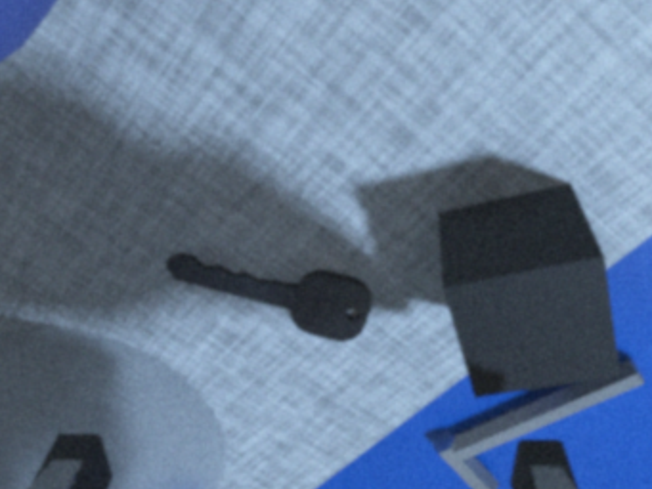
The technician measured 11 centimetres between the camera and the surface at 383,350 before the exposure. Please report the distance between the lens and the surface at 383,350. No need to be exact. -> 11 centimetres
